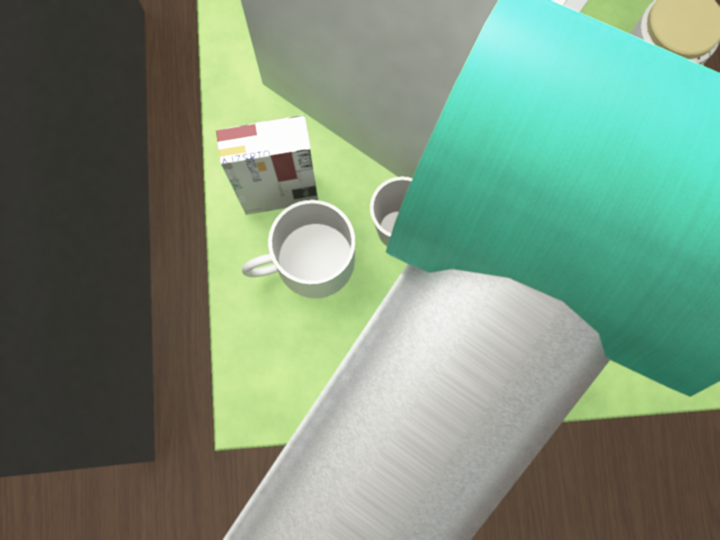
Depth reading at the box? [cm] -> About 76.9 centimetres
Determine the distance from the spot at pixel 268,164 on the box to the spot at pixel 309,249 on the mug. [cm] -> About 16 centimetres
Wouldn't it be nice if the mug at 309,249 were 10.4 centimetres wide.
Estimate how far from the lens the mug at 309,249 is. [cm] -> About 90.3 centimetres
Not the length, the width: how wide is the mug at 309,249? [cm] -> About 9.7 centimetres
